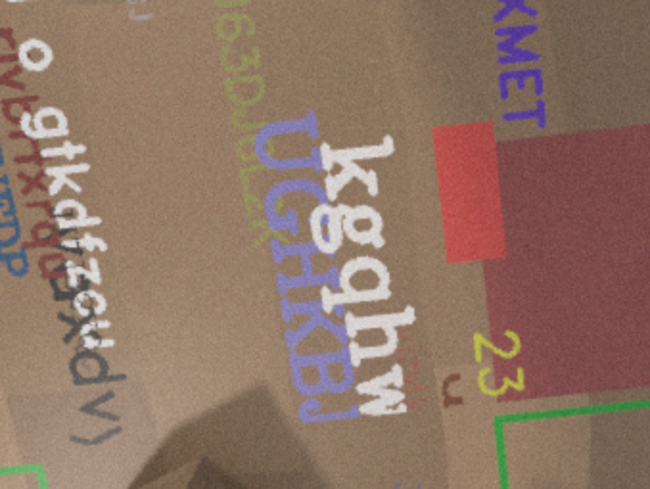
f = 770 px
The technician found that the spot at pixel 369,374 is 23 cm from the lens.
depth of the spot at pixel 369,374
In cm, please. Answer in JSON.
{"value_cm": 23}
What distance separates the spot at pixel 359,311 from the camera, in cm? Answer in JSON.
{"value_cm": 22.5}
